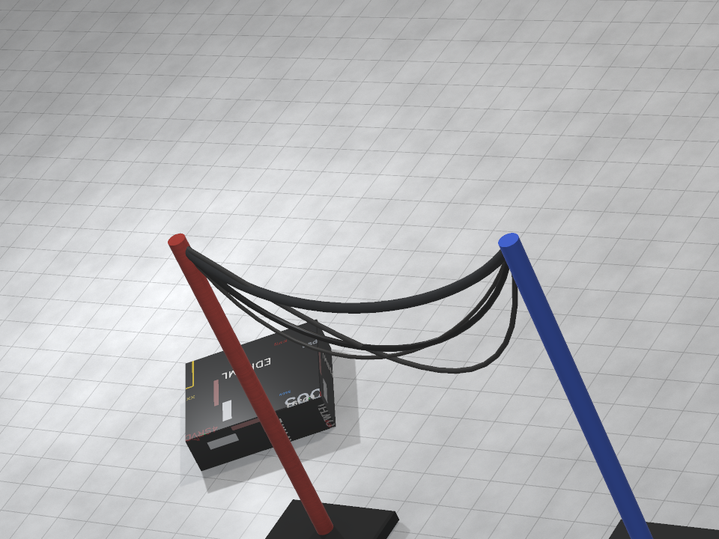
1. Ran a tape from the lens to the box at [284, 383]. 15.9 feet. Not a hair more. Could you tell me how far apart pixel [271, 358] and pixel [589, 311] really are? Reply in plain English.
It comes to 1.4 feet.
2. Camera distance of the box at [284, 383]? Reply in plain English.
According to the information above, 15.9 feet.
